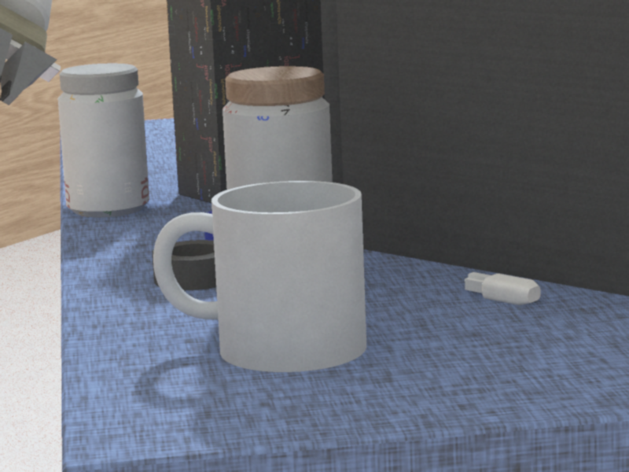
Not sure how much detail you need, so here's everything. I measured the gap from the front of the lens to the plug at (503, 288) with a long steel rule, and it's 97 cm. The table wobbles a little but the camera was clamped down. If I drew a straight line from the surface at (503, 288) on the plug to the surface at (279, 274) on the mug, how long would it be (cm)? 16.9 cm.
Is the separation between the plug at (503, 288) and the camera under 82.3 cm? No.
